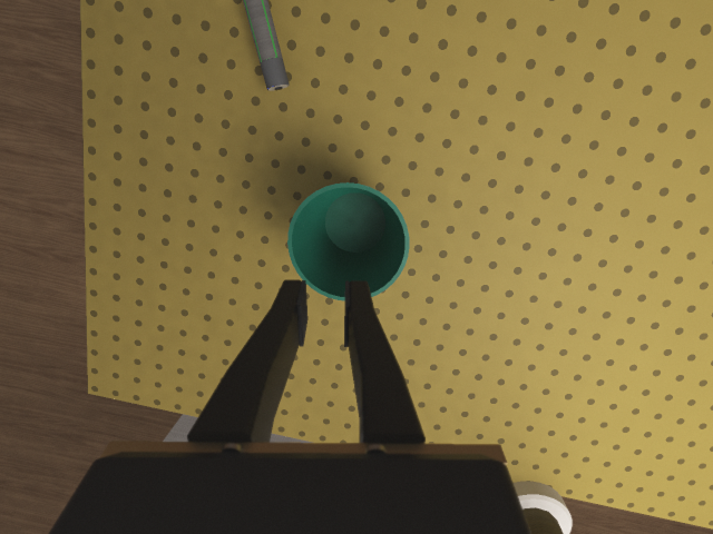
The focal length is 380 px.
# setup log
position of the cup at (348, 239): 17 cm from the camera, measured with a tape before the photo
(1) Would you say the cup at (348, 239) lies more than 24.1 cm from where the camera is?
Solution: No
